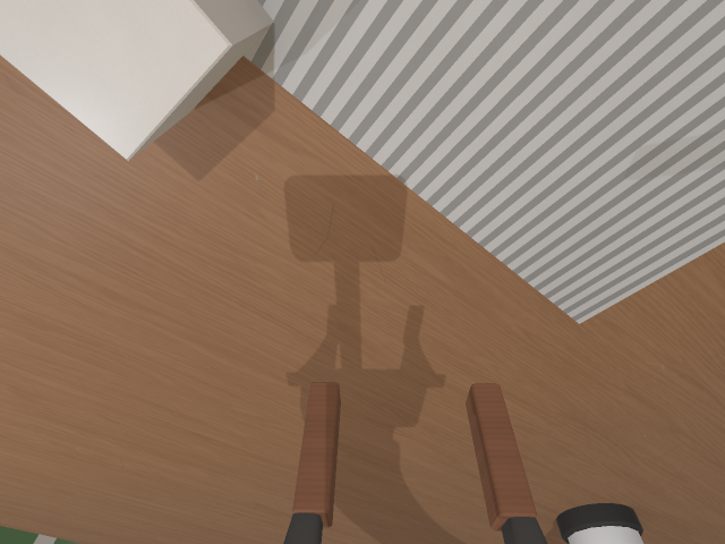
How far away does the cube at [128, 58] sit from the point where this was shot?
About 10.9 cm from the camera.

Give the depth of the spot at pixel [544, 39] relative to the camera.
The spot at pixel [544, 39] sits about 15.1 cm away.

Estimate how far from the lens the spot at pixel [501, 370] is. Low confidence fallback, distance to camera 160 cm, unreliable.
About 28.9 cm.

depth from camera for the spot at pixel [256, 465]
The spot at pixel [256, 465] sits about 40.9 cm away.

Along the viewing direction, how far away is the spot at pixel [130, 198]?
It's roughly 20.5 cm from the lens.

